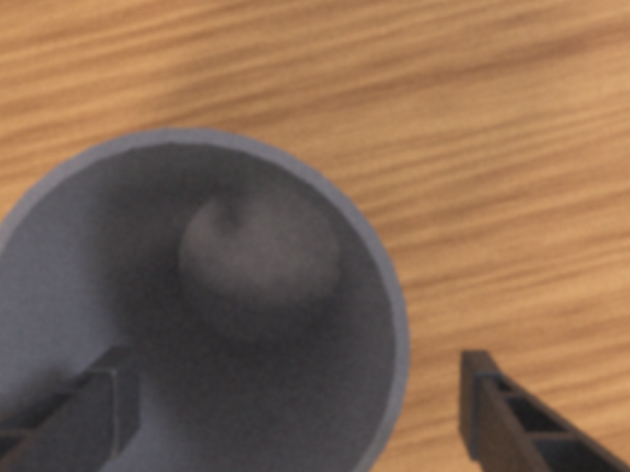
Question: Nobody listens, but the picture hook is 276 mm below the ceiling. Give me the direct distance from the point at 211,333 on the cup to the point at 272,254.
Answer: approximately 35 mm

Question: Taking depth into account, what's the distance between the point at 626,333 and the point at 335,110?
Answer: approximately 135 mm

